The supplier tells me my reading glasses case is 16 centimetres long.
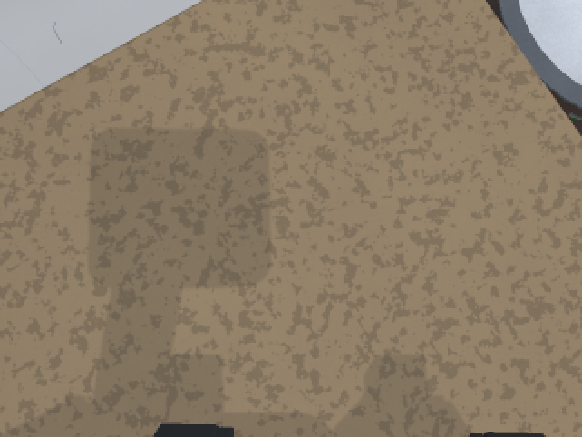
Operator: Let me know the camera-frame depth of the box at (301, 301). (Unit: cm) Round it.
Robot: 17
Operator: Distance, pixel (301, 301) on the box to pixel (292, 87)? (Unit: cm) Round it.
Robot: 6
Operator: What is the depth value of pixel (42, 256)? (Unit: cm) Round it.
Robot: 17
